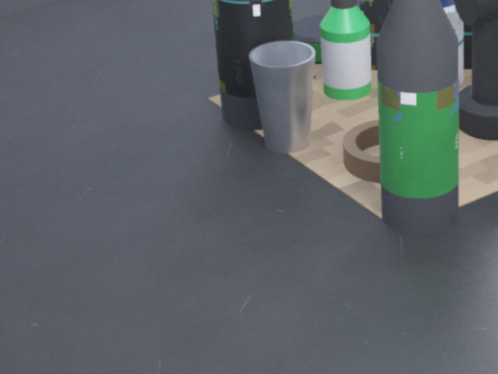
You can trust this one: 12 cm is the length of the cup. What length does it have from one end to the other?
The longest visible dimension of the cup is 12 cm.

